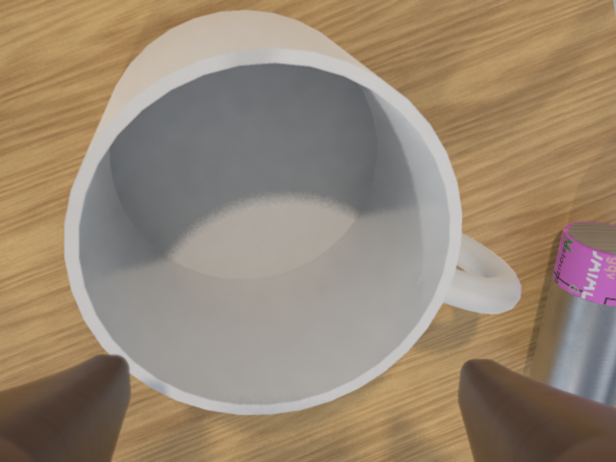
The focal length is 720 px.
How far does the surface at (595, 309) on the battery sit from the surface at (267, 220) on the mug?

11.6 centimetres

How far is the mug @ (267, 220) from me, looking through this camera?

24 centimetres

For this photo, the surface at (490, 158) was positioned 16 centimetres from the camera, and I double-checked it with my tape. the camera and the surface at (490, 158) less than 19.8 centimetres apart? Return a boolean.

True

